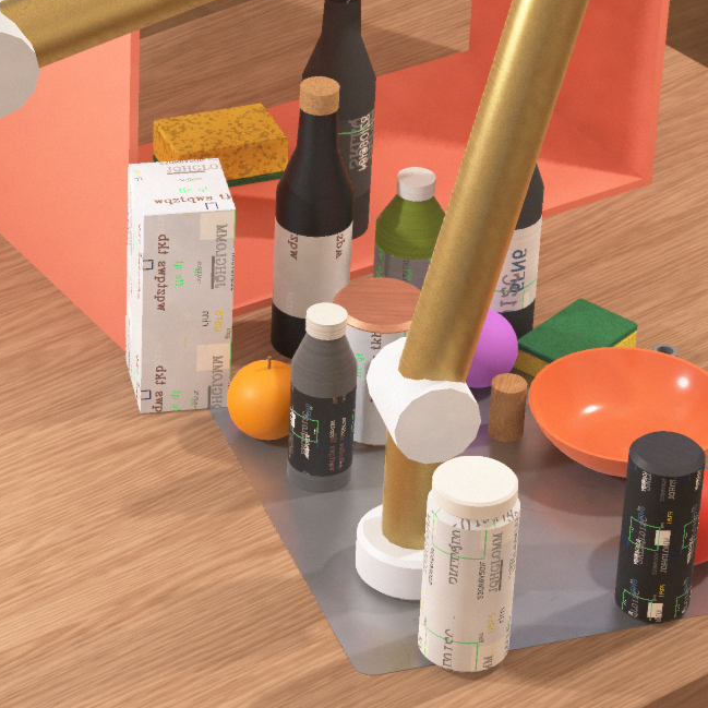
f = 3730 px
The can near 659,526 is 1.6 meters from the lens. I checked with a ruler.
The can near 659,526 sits 1.6 meters from the camera.
